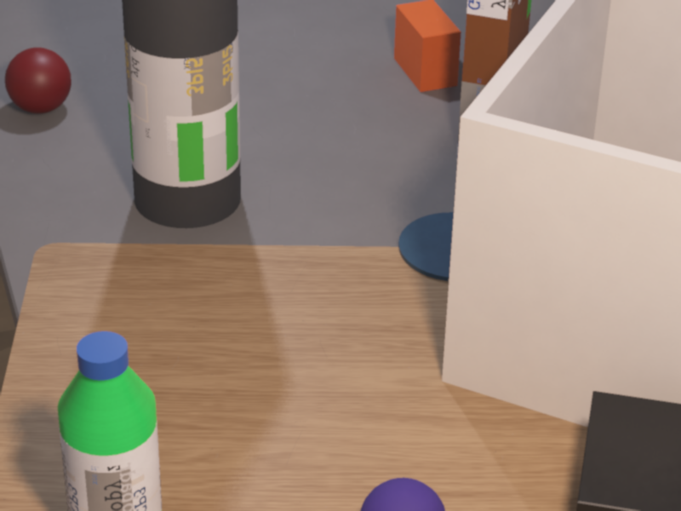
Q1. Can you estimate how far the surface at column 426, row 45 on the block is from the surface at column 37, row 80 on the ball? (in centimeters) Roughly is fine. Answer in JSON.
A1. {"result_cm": 35}

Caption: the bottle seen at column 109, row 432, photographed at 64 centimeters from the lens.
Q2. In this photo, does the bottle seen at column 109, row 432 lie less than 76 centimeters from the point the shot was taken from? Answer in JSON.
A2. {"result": true}

